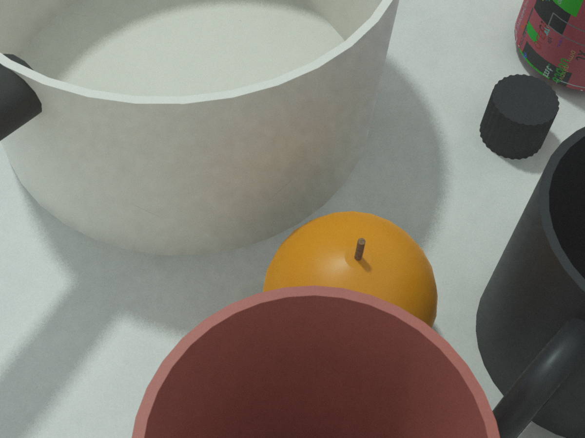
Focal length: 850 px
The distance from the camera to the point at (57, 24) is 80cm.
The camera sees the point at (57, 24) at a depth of 80cm.
